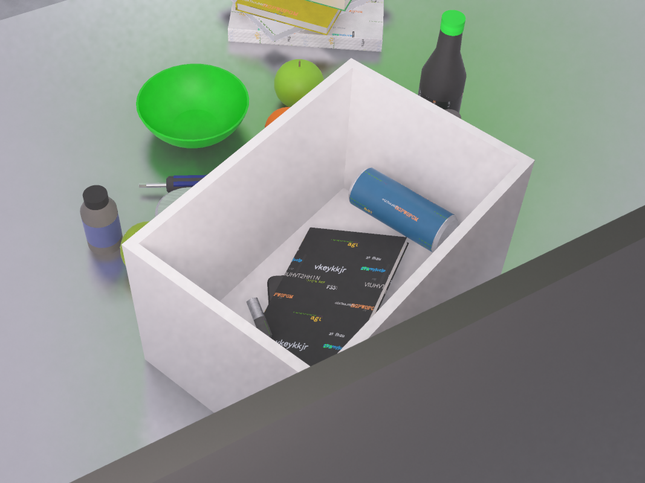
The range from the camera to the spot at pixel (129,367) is 115 centimetres.
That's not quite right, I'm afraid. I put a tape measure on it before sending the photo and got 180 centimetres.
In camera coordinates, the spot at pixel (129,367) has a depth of 180 centimetres.
